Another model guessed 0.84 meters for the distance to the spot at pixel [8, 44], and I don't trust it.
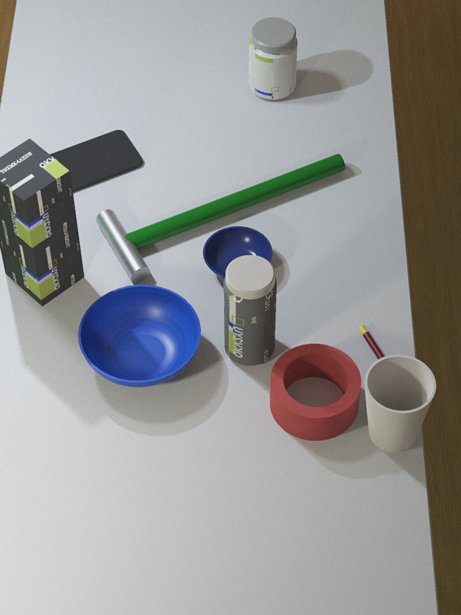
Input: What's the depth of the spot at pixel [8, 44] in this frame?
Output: 3.25 meters
